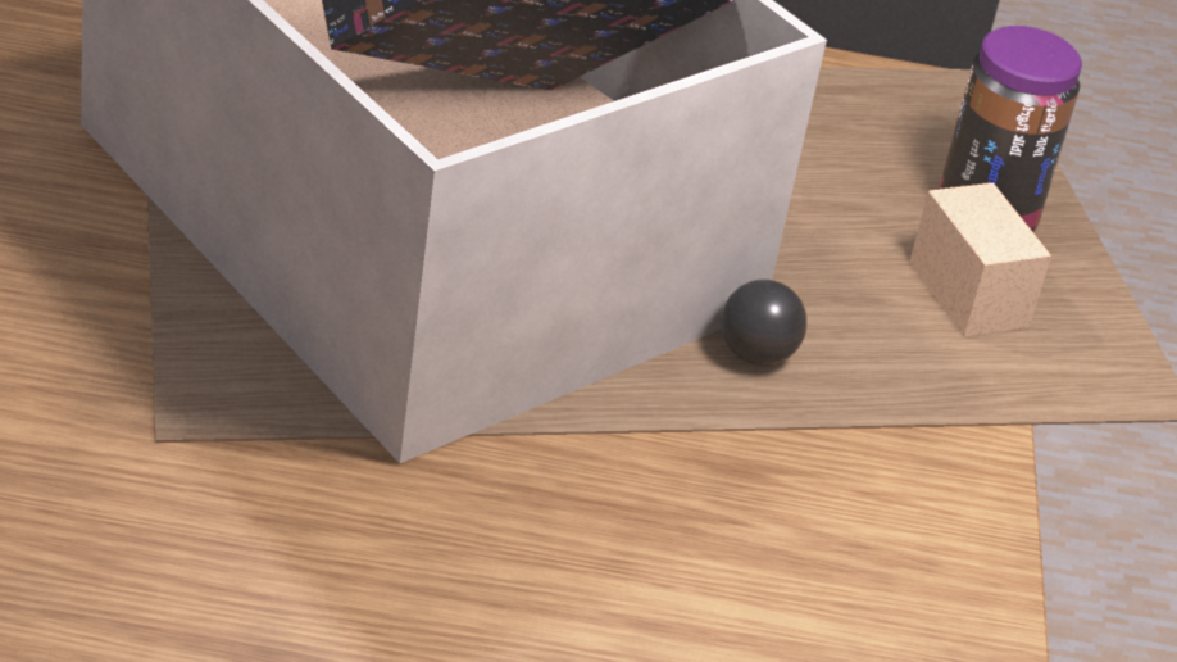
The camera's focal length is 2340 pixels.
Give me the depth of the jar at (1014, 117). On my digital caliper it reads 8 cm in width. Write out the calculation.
Real span ≈ 8.0 cm (as stated)
Opposite edges: (960, 107), (1063, 138)
Span in pixels = √((1063 − 960)² + (138 − 107)²) = 108 px
Depth = focal length × real span / span in pixels = 2340 × 8.0 / 108 = 173.3 cm
